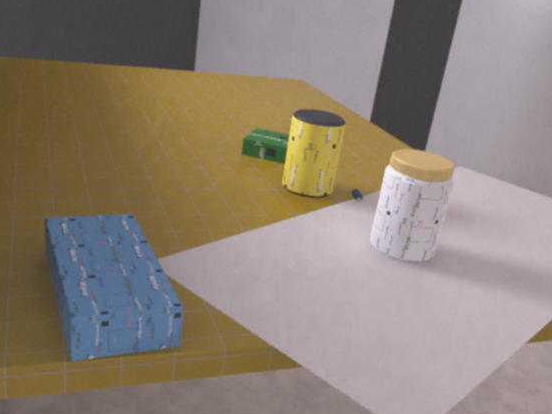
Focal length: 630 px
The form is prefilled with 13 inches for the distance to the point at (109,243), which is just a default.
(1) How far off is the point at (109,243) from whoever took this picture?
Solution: ~22.9 inches
